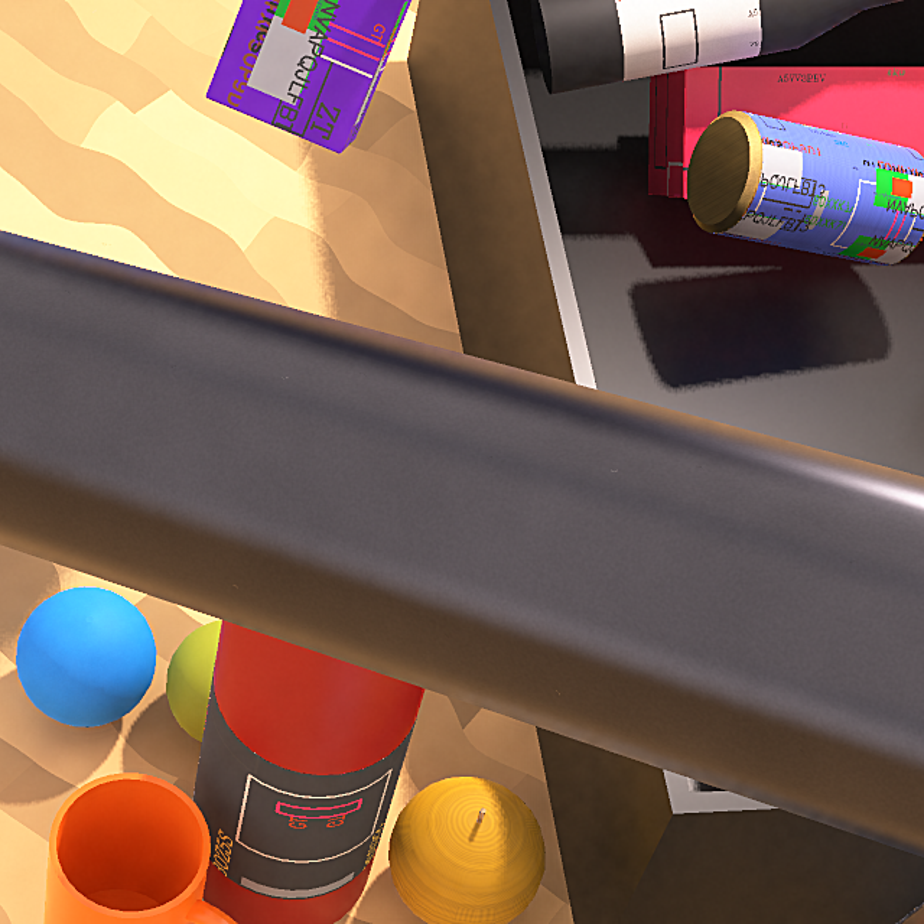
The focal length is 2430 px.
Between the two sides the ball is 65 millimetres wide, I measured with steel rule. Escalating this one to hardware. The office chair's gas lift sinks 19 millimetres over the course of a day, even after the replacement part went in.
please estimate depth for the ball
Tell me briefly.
1132 millimetres from the camera.
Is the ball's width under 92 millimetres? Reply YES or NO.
YES
